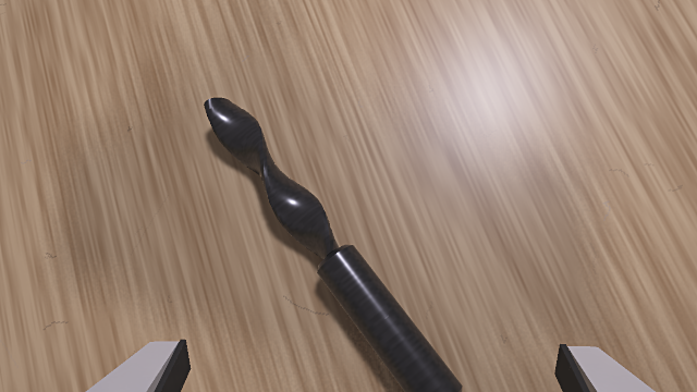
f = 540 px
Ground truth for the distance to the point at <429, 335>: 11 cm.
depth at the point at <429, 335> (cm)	11
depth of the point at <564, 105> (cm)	11.8
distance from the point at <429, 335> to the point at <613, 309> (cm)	3.7
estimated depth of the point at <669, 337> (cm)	10.5
